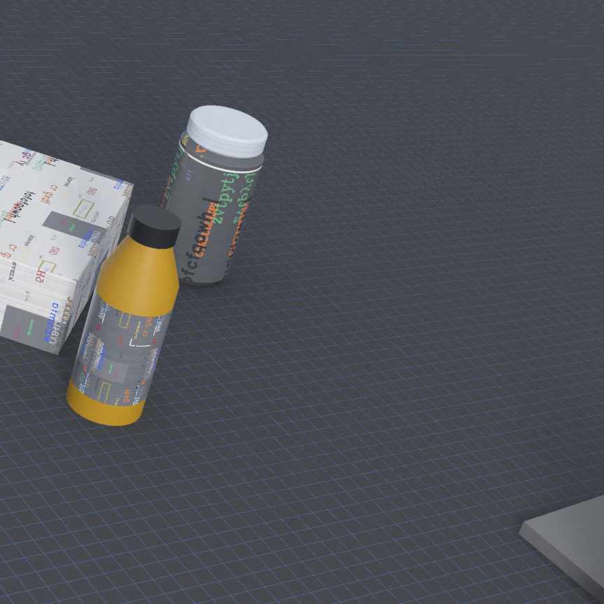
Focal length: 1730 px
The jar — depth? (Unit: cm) 122 cm
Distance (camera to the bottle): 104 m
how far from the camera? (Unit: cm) That 104 m doesn't fit this picture. I'd estimate 104 cm.
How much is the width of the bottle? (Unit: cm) 5 cm
